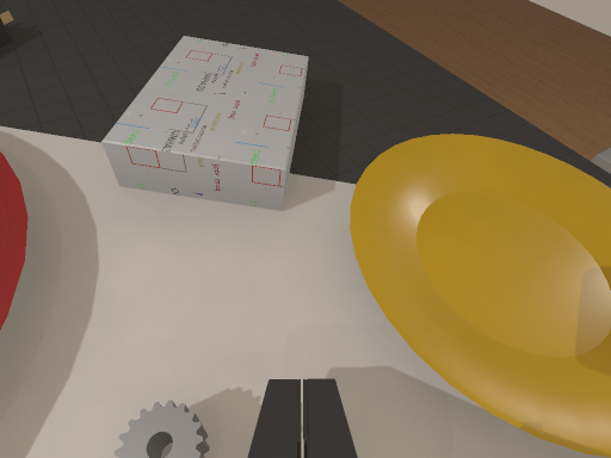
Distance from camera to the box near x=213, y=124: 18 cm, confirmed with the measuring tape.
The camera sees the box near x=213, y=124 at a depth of 18 cm.
